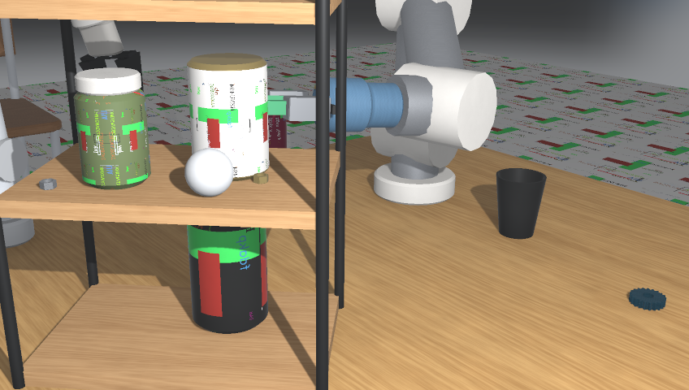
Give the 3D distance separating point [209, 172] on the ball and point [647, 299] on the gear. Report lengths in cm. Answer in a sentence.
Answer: The 3D distance between point [209, 172] on the ball and point [647, 299] on the gear comes to 54.4 cm.
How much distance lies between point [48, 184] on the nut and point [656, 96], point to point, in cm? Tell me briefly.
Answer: Straight-line distance, point [48, 184] on the nut to point [656, 96]: 485 cm.
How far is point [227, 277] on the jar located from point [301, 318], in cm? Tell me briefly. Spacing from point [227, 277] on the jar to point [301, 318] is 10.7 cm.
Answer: Straight-line distance, point [227, 277] on the jar to point [301, 318]: 10.7 cm.
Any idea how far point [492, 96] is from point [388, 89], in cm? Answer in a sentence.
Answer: Measured in 3D, the distance from point [492, 96] to point [388, 89] is 14.8 cm.
